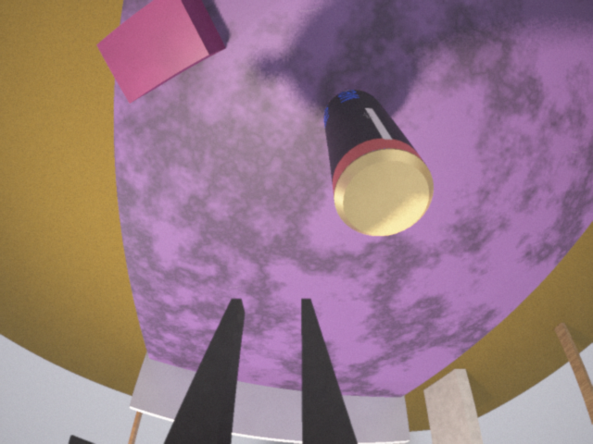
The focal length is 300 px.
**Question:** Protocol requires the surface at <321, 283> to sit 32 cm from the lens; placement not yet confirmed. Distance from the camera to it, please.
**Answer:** ~38.6 cm

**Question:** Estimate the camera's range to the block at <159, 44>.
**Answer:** ~17.1 cm

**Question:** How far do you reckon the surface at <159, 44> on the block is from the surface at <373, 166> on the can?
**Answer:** ~17 cm

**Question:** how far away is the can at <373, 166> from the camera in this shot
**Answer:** ~13.4 cm

